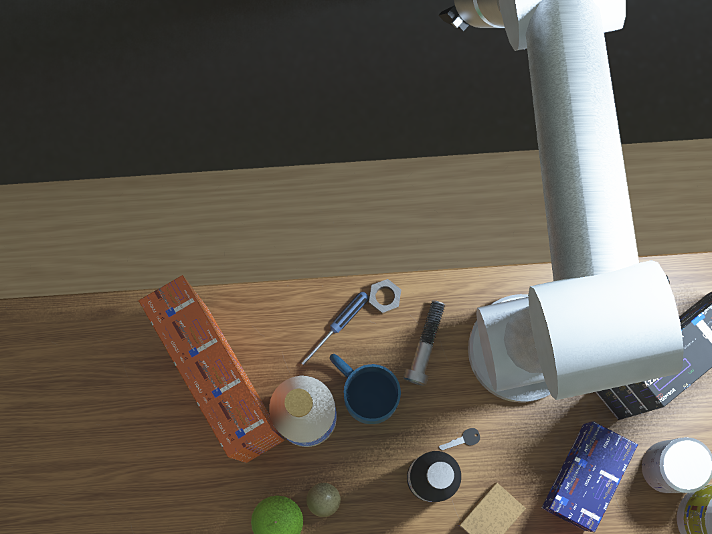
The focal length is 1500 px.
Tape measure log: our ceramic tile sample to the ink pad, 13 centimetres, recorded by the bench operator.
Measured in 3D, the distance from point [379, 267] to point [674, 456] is 116 centimetres.
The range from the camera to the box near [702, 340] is 165 centimetres.
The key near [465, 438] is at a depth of 191 centimetres.
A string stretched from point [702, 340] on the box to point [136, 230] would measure 149 centimetres.
